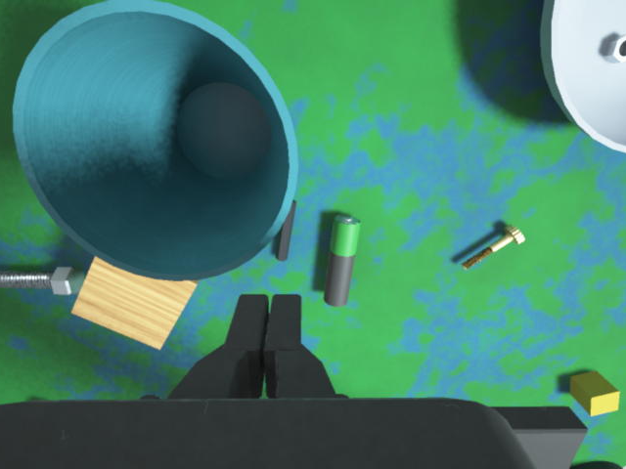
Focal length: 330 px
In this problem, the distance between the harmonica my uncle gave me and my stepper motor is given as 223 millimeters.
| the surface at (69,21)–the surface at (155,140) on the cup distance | 87 millimeters |
